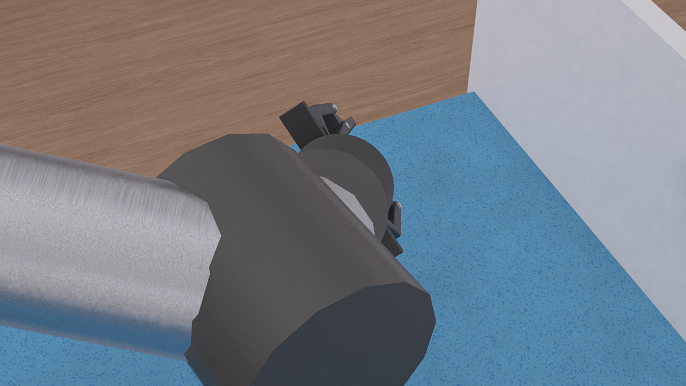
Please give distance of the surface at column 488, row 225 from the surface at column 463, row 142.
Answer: Around 10.6 centimeters.
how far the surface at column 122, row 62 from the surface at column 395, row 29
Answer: It's about 59.2 centimeters.
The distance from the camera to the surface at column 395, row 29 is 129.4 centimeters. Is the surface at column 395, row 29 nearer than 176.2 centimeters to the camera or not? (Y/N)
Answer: Y
